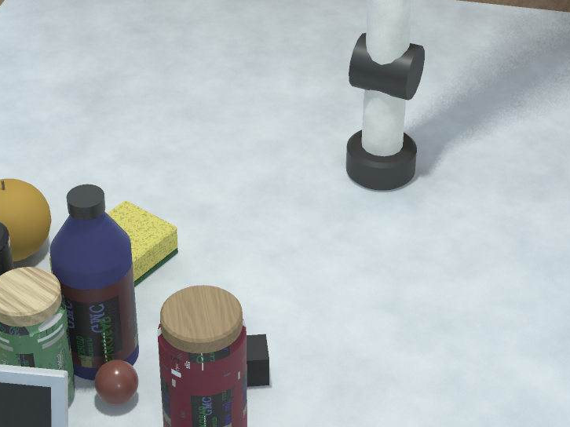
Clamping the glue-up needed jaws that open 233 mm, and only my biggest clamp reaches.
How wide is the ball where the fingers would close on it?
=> I'd put it at 36 mm.
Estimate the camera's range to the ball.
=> Roughly 1068 mm.
